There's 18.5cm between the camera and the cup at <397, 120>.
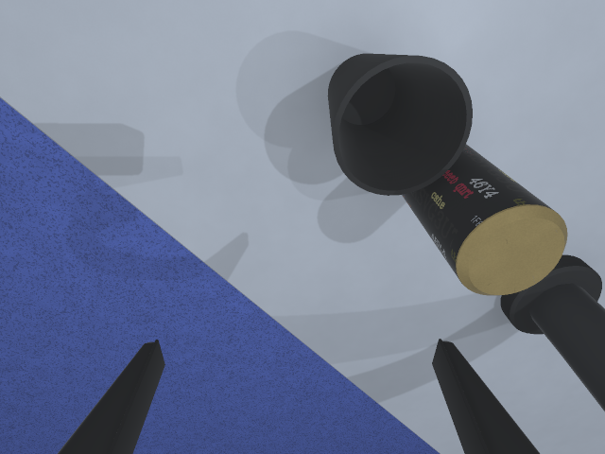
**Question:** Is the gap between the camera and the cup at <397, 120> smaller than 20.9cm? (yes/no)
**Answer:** Yes

